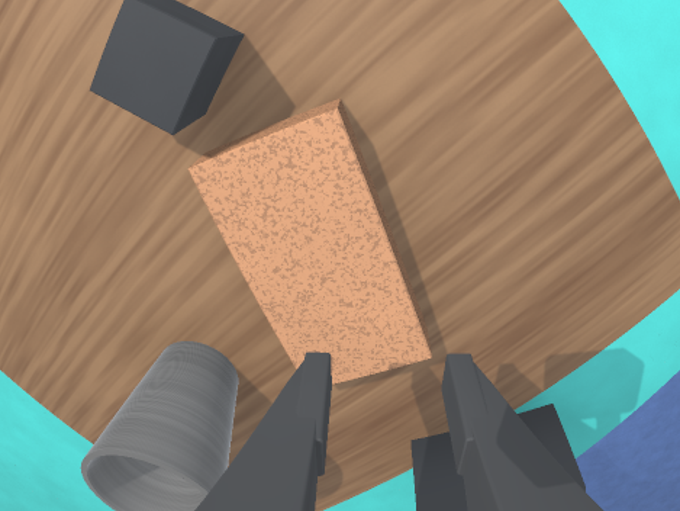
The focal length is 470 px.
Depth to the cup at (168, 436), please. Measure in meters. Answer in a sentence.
The camera is 0.18 metres from the cup at (168, 436).

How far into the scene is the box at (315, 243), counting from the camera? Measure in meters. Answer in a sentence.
I'd estimate 0.18 metres.

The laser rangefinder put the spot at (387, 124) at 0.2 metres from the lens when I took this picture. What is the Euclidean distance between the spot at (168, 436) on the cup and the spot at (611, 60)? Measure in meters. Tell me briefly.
0.27 metres

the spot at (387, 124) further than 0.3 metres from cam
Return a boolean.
False

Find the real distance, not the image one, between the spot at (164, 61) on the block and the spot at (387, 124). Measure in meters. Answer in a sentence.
It comes to 0.1 metres.

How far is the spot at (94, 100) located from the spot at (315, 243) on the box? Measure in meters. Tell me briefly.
Straight line: 0.13 metres.

